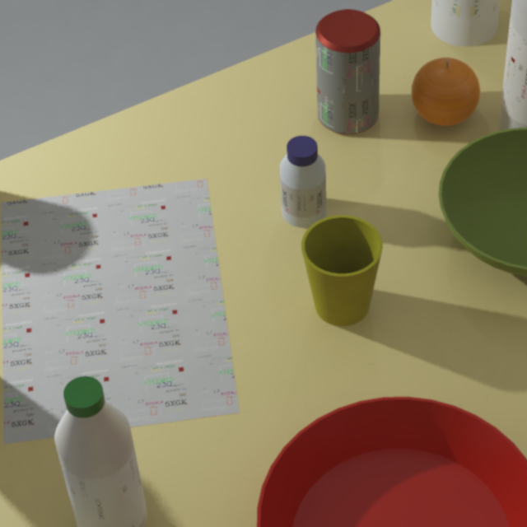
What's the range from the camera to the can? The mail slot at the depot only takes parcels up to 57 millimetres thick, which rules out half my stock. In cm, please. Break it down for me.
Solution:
Physical size ~ 13.2 cm
Opposite edges: (347, 9), (347, 133)
Apparent size = 133 - 9 = 124 px
Focal length ~ 1480 px
Distance = focal length * physical size / apparent size = 1480 * 13.2 / 124 = 157.5 cm
